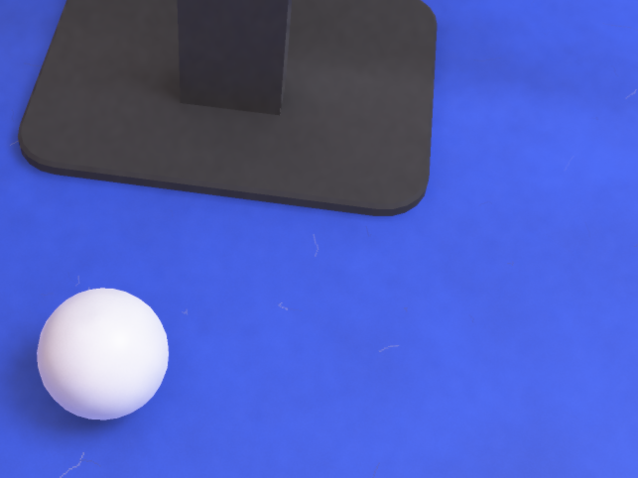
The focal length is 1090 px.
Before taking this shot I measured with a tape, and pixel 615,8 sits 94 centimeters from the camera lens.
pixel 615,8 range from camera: 94 centimeters
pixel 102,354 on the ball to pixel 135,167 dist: 19.9 centimeters
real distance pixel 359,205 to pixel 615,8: 32.8 centimeters
